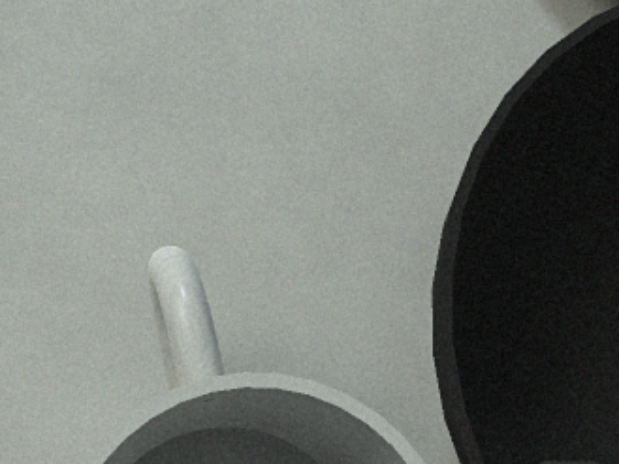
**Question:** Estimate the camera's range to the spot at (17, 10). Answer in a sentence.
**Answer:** Measured from the camera, the spot at (17, 10) is 31 cm away.

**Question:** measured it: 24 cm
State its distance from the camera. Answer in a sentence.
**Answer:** Seen from the camera, the spot at (17, 10) lies at a depth of 24 cm.

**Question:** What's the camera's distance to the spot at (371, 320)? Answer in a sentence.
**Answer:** The distance from the camera to the spot at (371, 320) is 23 cm.

